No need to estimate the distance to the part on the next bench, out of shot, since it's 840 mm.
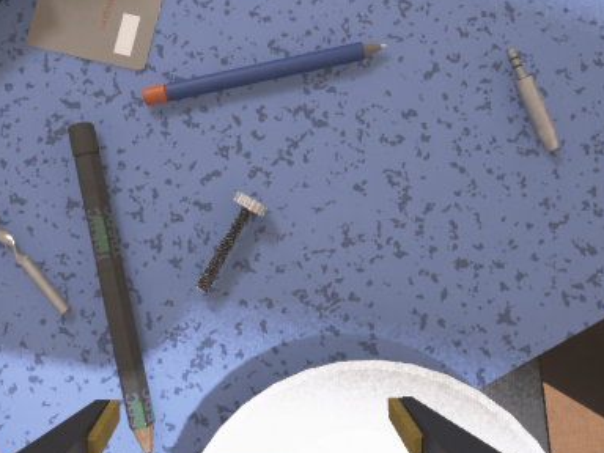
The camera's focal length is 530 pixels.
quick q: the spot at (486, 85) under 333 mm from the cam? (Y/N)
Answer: Y
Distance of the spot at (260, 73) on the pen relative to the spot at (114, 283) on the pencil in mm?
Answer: 104
